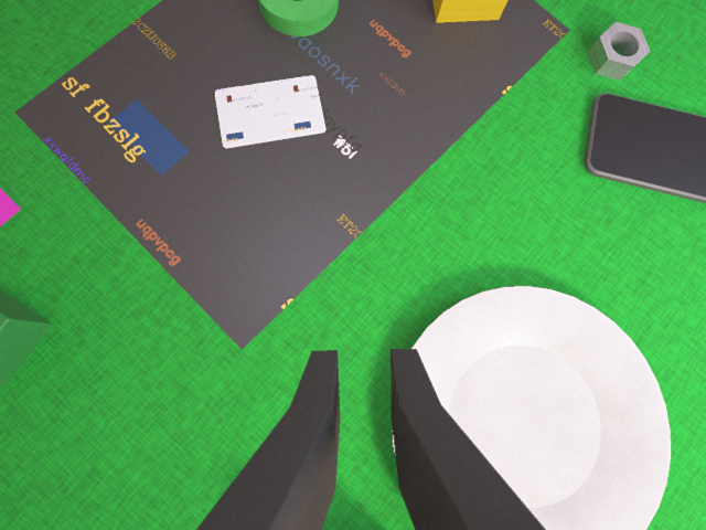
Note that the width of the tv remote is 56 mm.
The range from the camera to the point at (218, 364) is 340 mm.
